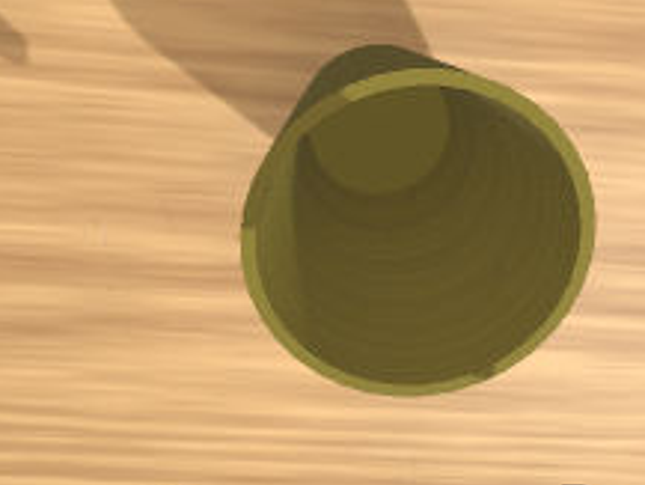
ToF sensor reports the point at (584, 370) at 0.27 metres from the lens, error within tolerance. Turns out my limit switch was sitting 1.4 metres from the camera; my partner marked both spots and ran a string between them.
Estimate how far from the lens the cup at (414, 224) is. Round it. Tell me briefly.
The depth of the cup at (414, 224) is 0.22 metres.
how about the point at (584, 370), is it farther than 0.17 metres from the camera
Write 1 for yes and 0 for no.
1
